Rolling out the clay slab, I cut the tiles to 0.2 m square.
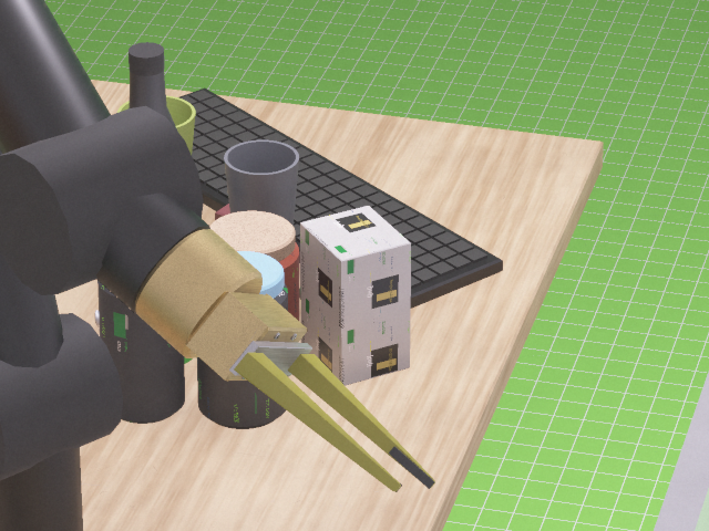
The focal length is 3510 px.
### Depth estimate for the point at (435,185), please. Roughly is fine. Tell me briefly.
Roughly 3.2 m from the viewpoint.

